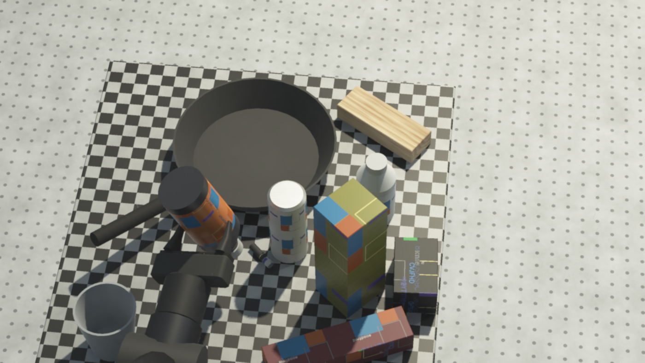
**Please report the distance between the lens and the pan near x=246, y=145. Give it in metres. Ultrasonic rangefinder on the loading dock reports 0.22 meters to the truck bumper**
about 2.33 meters

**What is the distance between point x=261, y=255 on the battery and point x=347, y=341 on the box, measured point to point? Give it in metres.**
about 0.2 meters

